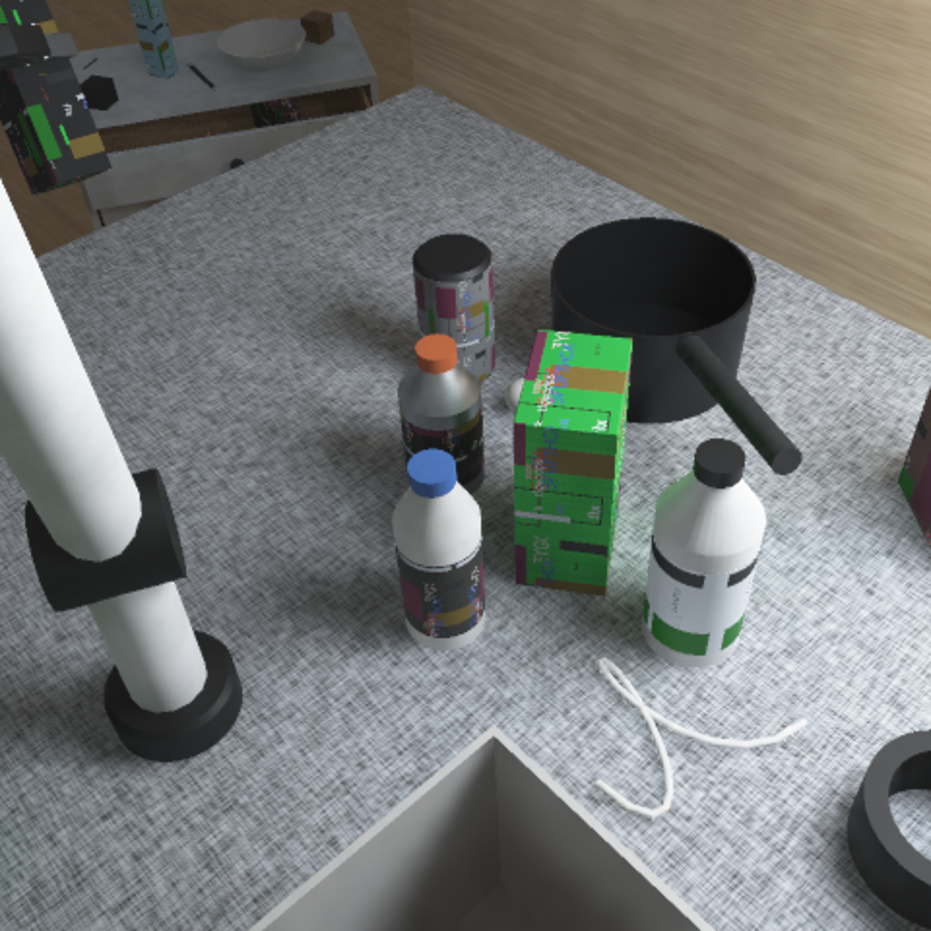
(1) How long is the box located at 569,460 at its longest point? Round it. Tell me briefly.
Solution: Estimated 19cm.
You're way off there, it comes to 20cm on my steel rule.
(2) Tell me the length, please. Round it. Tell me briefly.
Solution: 20cm.
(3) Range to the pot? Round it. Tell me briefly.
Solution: 109cm from the camera.
